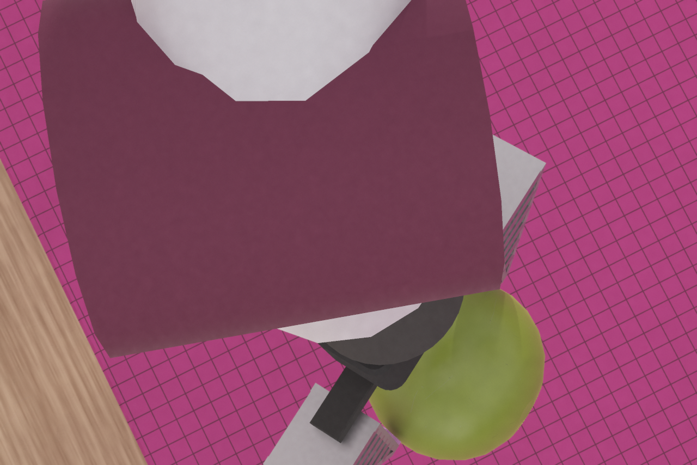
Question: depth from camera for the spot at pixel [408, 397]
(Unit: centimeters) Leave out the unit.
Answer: 62.4

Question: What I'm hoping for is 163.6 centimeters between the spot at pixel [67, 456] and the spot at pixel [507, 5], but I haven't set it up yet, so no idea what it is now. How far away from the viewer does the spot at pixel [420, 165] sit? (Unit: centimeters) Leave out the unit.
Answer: 37.9

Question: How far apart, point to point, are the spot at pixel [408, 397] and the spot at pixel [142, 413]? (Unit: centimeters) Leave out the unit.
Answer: 30.8

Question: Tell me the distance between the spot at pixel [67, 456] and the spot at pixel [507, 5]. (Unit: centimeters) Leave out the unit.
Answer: 106

